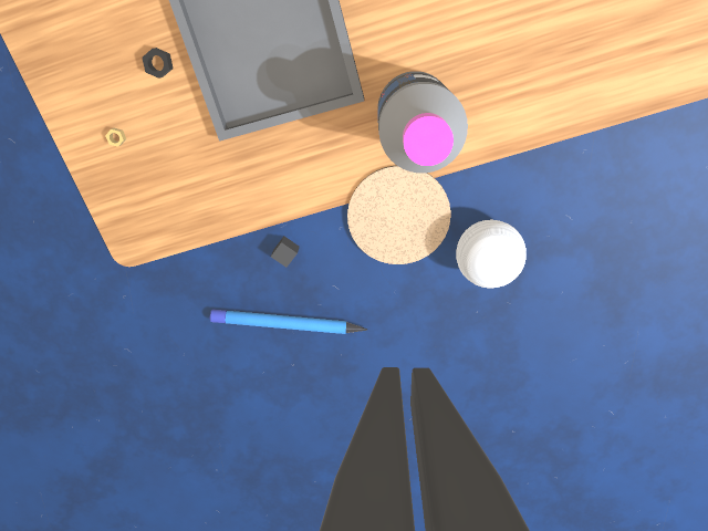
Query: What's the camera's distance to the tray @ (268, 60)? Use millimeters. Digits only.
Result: 468
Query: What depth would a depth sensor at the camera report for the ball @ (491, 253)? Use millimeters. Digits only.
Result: 474
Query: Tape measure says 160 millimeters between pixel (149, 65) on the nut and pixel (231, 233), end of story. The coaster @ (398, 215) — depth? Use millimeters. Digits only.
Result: 548
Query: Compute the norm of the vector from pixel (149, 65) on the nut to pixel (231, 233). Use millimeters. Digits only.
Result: 160
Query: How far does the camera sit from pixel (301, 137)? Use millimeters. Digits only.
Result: 528
